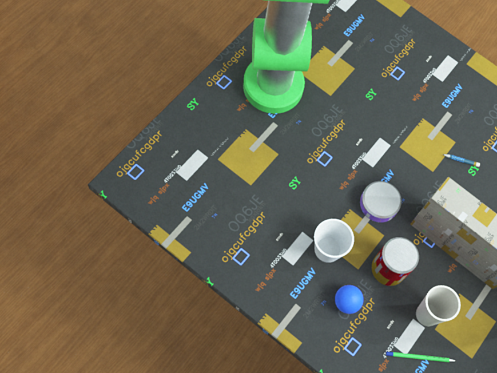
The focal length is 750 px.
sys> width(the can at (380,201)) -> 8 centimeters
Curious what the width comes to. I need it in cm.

8 centimeters

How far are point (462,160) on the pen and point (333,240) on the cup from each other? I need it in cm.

Approx. 34 centimeters

